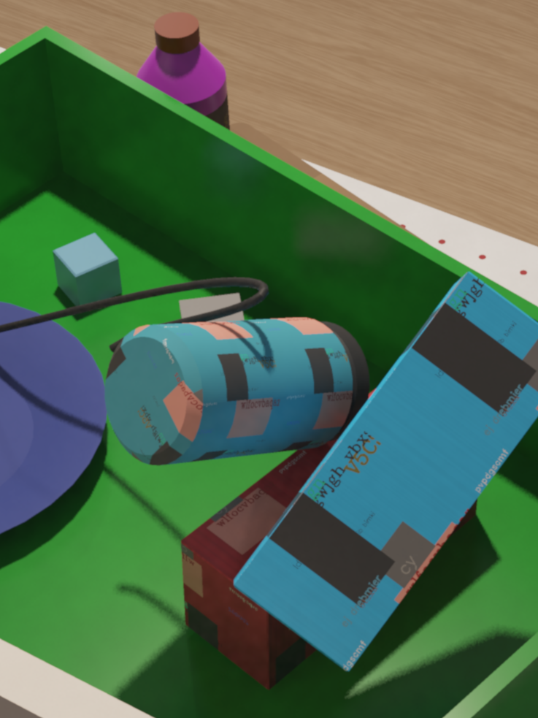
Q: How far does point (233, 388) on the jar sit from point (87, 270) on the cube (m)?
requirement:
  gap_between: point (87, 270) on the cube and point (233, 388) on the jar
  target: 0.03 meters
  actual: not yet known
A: Roughly 0.33 meters in a straight line.
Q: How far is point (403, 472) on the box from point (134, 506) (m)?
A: Close to 0.27 meters.
